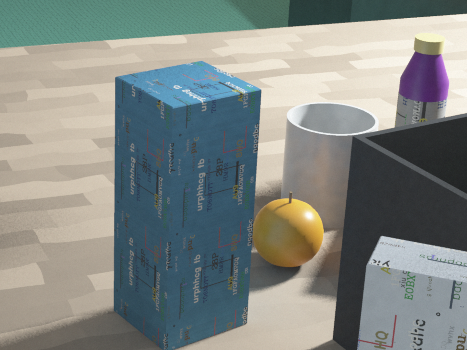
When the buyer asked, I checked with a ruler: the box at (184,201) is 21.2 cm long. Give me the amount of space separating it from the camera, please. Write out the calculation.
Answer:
Physical span = 21.2 cm, as given
Edges: (185, 345), (188, 63)
Apparent span = √((188 − 185)² + (345 − 63)²) = 282 px
Focal length ≈ 1170 px
Depth = focal length × physical span / apparent span = 1170 × 21.2 / 282 = 88.0 cm
